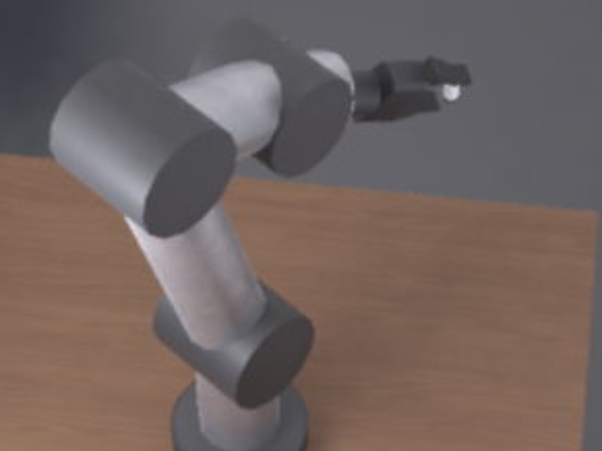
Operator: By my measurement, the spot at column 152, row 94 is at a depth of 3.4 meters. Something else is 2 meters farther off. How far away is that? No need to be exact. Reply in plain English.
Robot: That comes to 5.4 meters.
